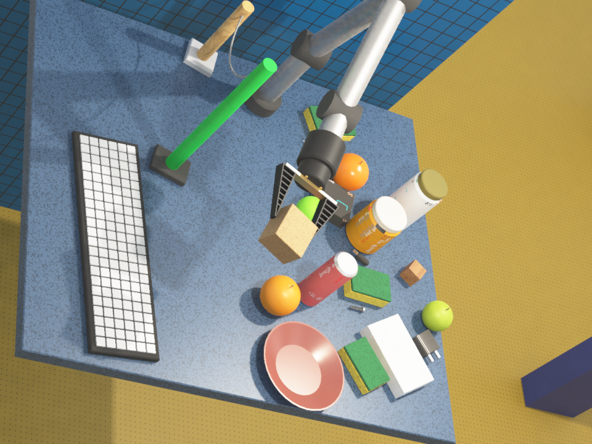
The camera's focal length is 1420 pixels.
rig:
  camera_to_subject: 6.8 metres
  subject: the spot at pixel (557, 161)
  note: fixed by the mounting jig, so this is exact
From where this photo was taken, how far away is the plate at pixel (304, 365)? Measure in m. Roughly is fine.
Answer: ~3.6 metres
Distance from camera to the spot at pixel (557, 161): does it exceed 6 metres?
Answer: yep
